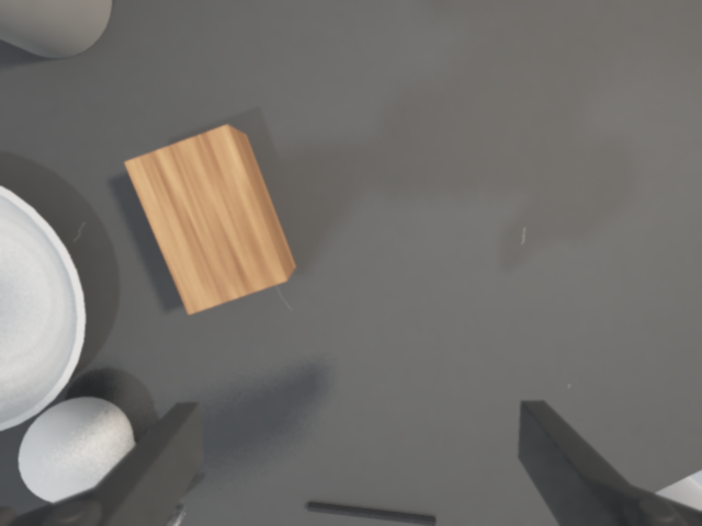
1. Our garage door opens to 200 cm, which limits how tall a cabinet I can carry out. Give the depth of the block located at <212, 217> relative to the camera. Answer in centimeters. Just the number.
17.3
